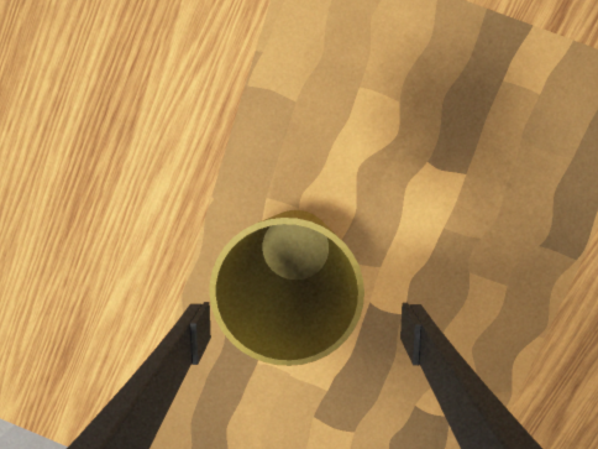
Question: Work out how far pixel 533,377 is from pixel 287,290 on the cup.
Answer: 196 mm

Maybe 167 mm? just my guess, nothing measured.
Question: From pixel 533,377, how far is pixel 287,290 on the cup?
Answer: 196 mm

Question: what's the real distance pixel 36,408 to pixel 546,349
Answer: 389 mm

